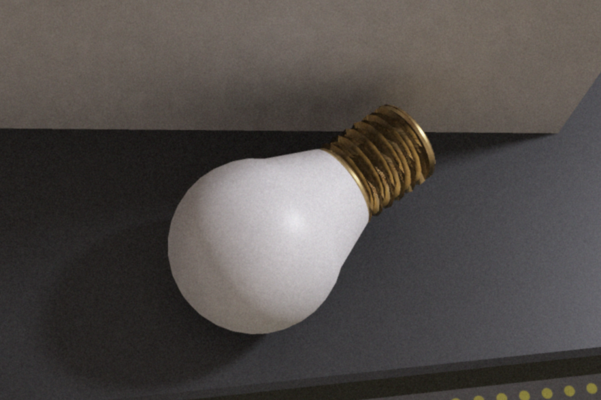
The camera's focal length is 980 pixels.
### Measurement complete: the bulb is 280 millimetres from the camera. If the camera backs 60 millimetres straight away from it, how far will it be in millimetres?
340 millimetres

